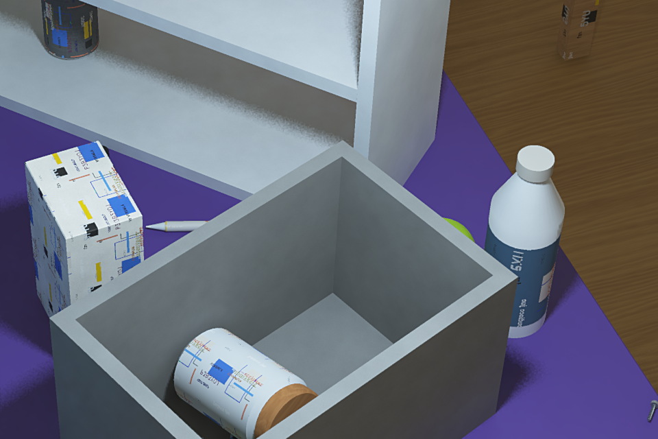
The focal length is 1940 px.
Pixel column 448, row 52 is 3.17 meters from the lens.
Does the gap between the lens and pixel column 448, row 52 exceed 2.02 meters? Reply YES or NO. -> YES
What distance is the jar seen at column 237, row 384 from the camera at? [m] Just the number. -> 1.53
